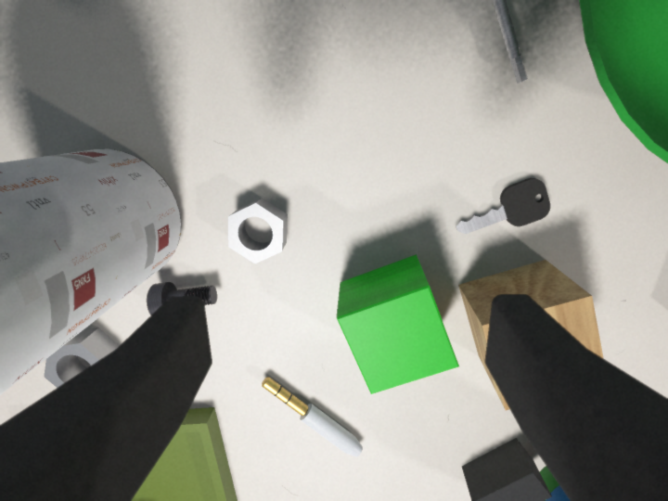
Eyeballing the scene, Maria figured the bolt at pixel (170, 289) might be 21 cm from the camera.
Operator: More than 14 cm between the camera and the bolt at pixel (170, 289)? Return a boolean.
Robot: true
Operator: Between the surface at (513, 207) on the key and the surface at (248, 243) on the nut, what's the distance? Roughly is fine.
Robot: 13 cm
